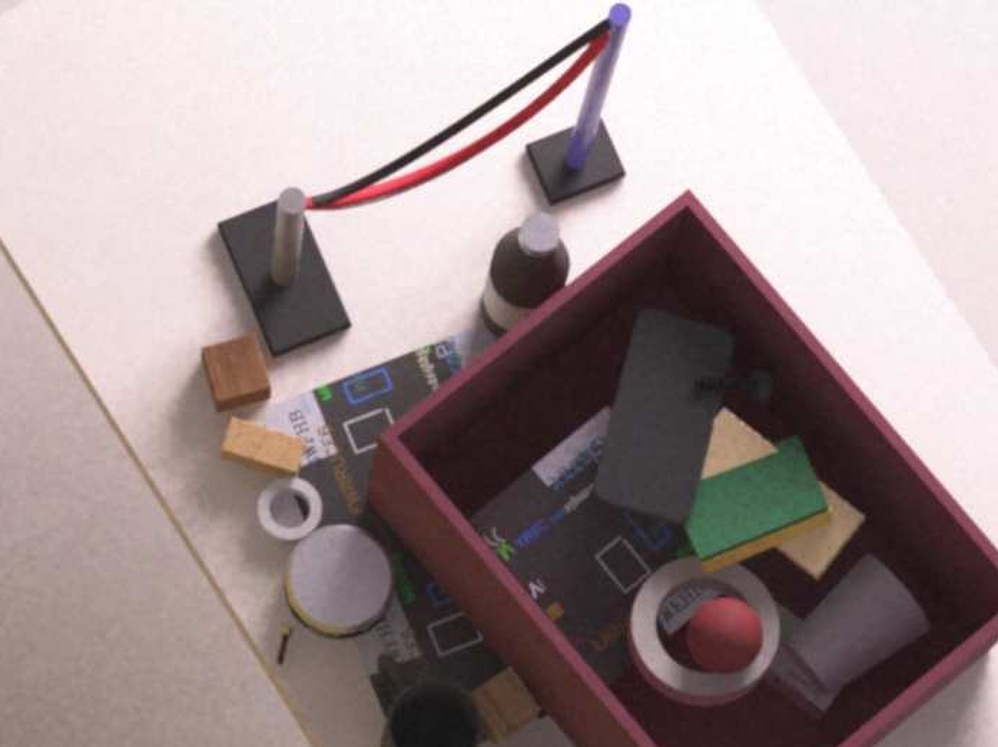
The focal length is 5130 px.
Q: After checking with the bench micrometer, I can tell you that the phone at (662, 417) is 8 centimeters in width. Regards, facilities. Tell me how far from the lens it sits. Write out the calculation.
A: Real span ≈ 8.0 cm (as stated)
Endpoints: (615, 404), (712, 428)
Apparent span = √((712 - 615)² + (428 - 404)²) = 100 px
Distance from the camera = focal length · real span / apparent span = 5130 · 8.0 / 100 = 410.4 cm
